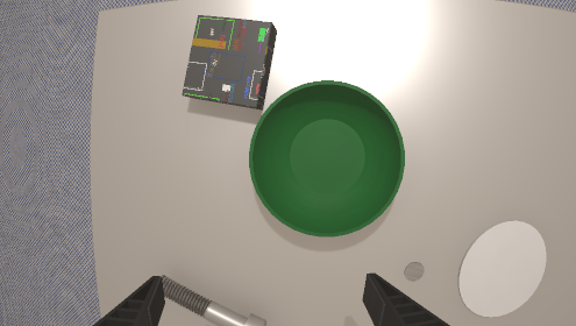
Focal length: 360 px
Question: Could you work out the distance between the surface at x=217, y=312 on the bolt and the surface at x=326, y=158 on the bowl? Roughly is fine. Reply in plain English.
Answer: The vector from the surface at x=217, y=312 on the bolt to the surface at x=326, y=158 on the bowl has a length of 17 cm.

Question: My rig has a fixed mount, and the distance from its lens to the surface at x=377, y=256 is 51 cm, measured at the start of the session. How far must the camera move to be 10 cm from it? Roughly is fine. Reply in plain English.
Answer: Going by the figure you gave, it's 41 cm.

